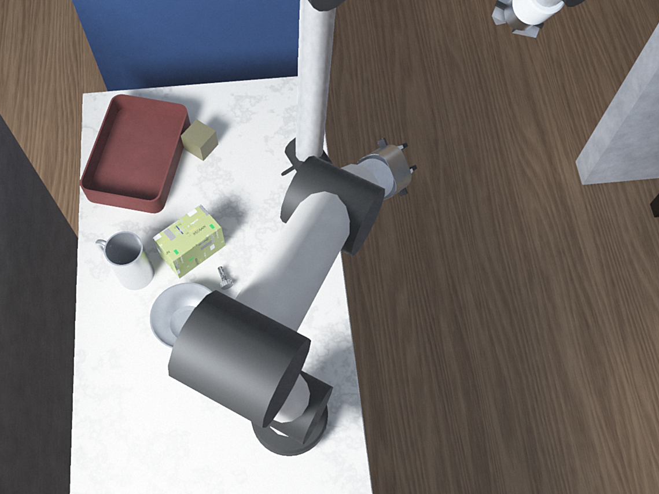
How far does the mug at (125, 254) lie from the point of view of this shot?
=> Somewhere near 1.437 meters.
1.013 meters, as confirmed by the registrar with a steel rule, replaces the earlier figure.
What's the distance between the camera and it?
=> From what you told me, 1.013 meters.
